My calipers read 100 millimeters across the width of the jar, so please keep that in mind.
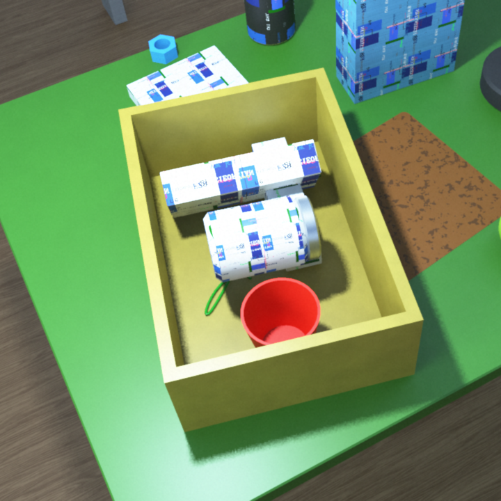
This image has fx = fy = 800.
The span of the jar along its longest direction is 154 millimeters.
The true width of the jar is 100 millimeters.
